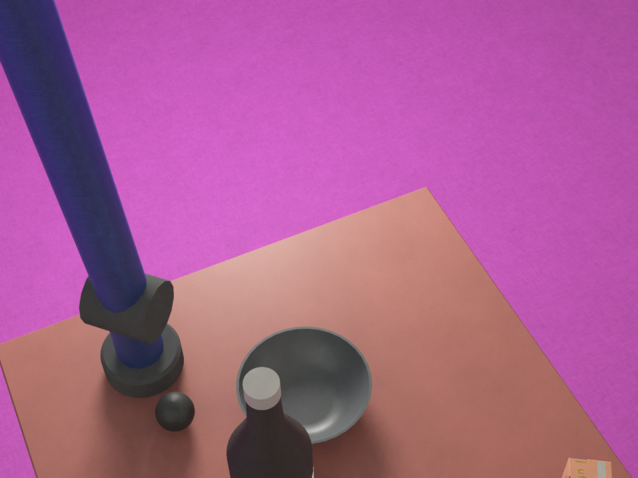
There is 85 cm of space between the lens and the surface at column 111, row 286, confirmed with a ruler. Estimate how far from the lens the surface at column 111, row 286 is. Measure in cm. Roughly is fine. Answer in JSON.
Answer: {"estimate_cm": 85}
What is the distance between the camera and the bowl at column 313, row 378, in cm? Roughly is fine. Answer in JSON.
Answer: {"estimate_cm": 97}
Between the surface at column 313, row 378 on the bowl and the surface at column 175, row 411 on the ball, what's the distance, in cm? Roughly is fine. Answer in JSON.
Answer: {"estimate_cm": 13}
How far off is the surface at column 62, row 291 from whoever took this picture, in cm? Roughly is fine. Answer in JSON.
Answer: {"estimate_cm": 180}
